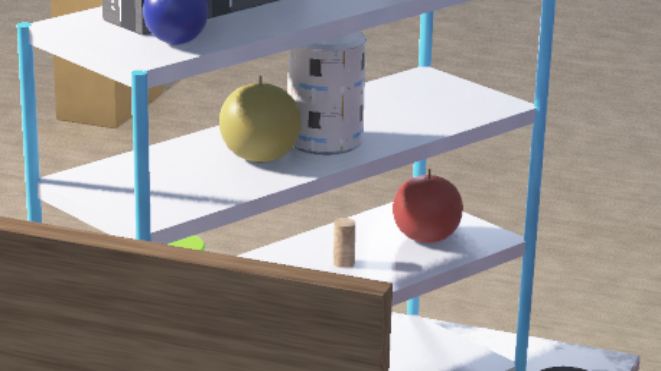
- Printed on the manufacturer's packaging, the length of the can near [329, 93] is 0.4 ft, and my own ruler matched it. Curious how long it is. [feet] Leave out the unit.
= 0.4
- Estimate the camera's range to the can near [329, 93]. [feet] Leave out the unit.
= 6.8
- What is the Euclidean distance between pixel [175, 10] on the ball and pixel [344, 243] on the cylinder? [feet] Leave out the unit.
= 1.5
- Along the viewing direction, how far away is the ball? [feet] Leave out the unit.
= 6.1
